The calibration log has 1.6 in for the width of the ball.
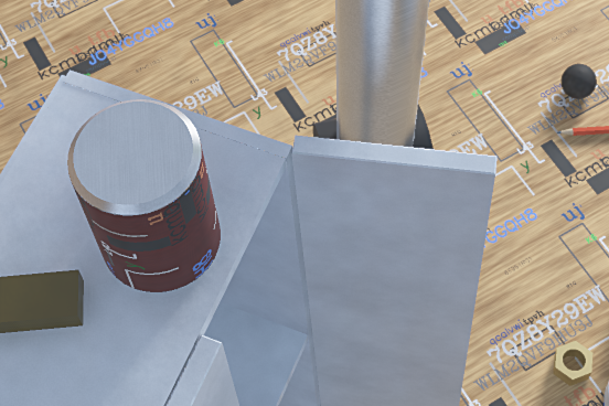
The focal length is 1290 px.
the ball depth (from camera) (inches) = 58.9
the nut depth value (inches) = 53.2
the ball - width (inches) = 1.6
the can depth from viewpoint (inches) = 26.6
